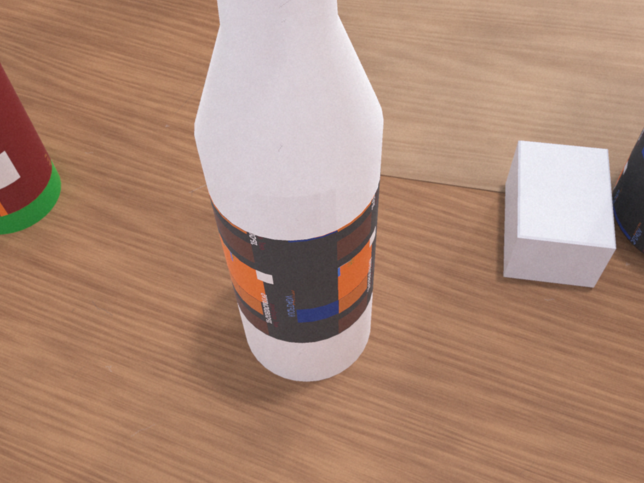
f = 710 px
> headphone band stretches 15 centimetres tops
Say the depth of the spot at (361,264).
26.2 centimetres
